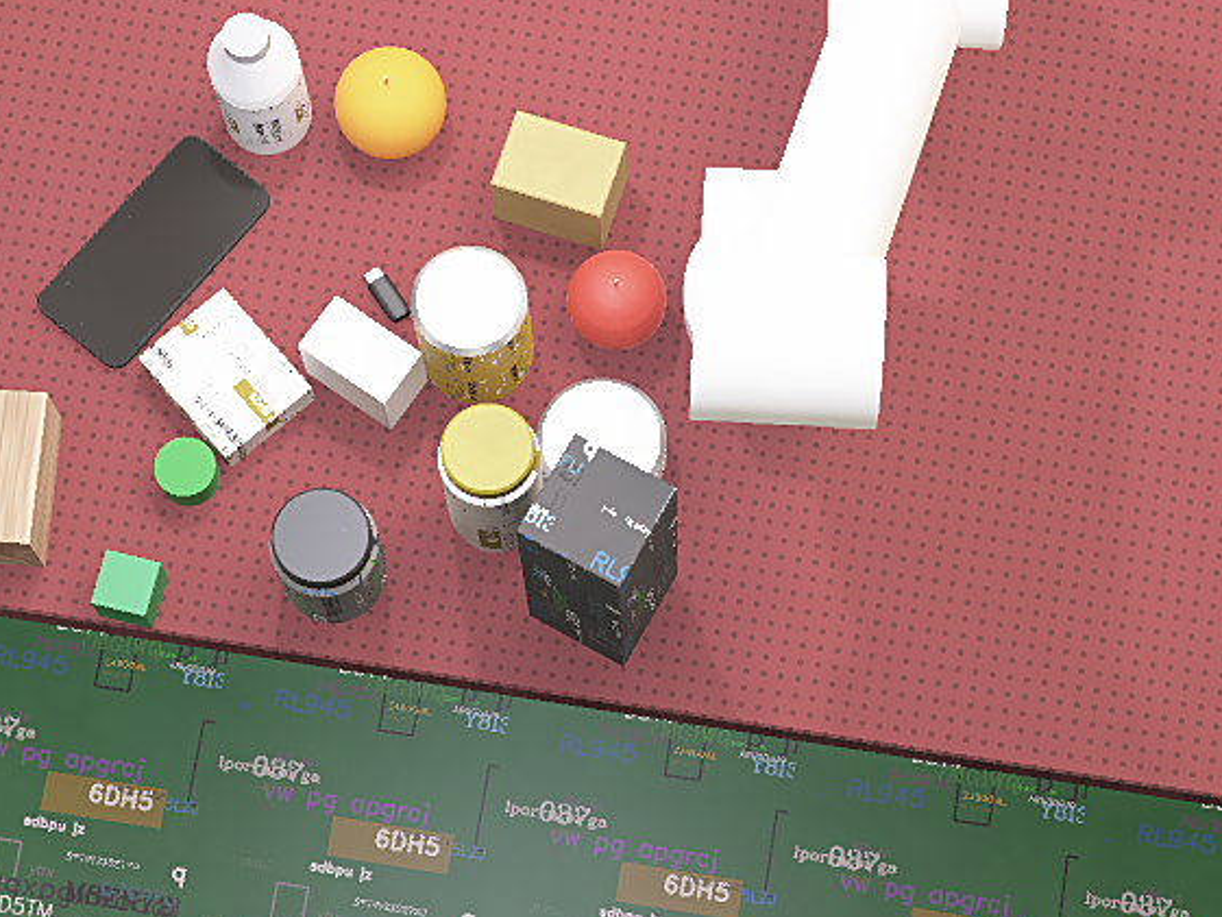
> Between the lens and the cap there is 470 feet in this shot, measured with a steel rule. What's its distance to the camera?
That 470 feet doesn't fit this picture. I'd estimate 7.5 feet.
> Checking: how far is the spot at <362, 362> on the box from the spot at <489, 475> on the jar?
around 0.5 feet
